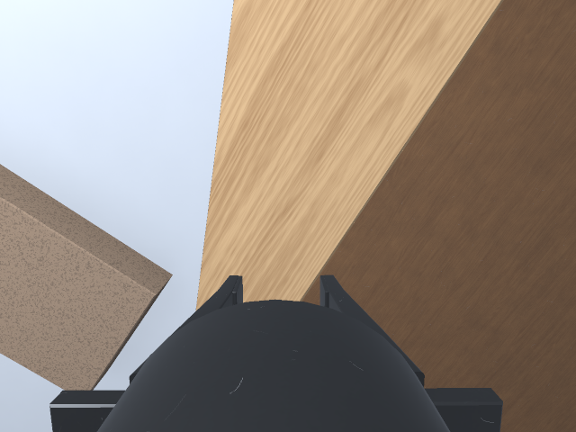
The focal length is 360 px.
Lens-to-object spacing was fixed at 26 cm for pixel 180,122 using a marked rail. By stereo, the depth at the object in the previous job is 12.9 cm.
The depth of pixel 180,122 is 26 cm.
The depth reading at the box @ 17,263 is 25.1 cm.
